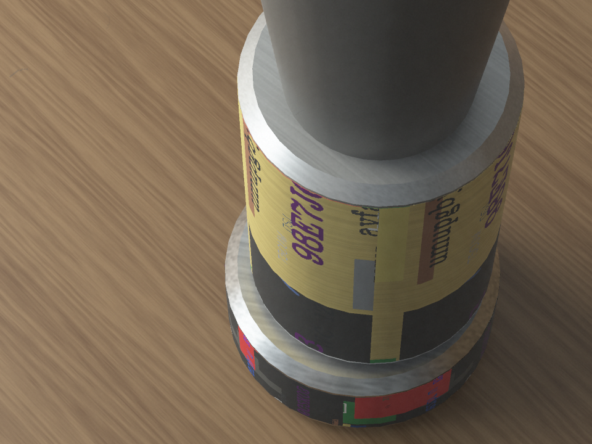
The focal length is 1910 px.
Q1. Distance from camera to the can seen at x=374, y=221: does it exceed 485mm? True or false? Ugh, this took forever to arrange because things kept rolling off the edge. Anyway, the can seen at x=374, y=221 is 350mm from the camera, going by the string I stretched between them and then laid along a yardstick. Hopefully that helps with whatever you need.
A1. false

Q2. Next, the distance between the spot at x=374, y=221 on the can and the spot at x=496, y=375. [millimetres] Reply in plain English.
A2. Going straight from the spot at x=374, y=221 on the can to the spot at x=496, y=375 covers 101mm.

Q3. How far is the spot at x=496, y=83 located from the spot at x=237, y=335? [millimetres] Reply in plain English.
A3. The vector from the spot at x=496, y=83 to the spot at x=237, y=335 has a length of 106mm.

